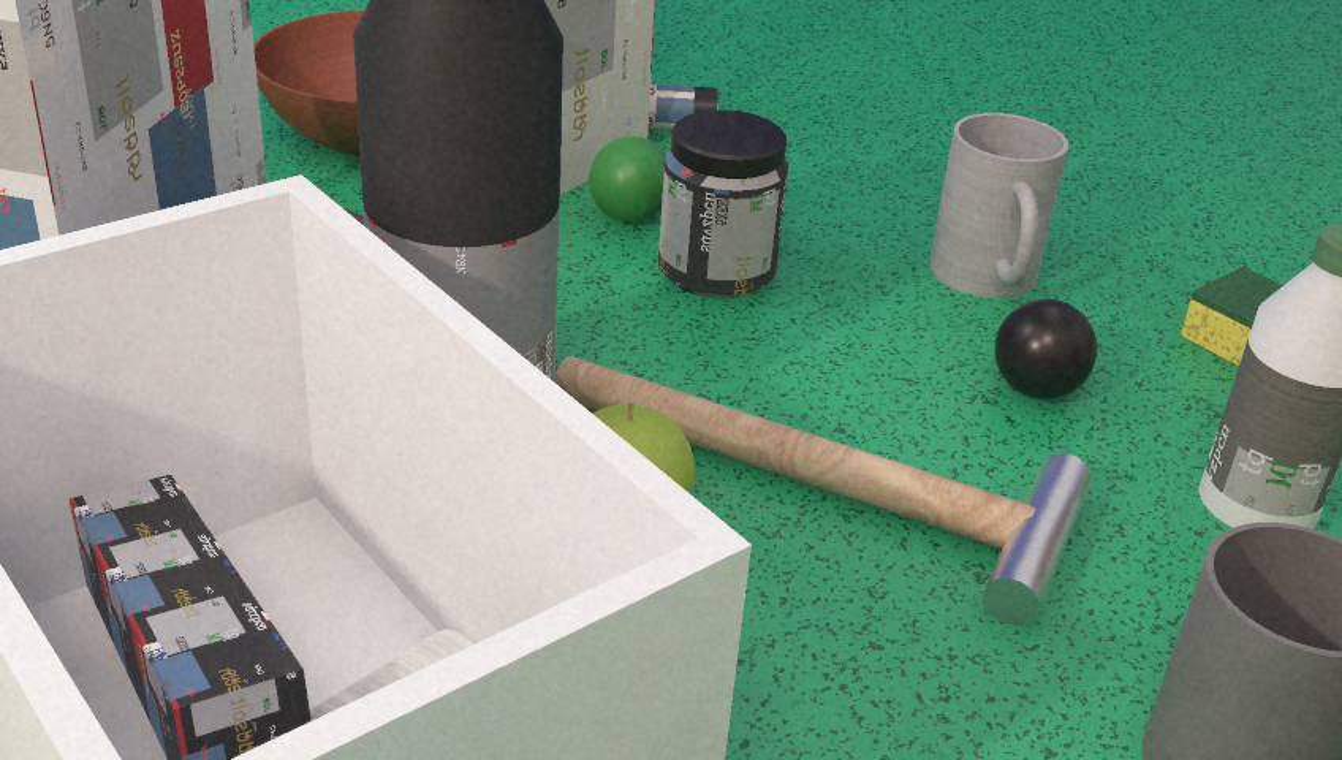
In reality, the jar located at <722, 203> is 7.3cm wide.
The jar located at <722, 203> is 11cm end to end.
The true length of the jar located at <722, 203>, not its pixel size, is 11cm.
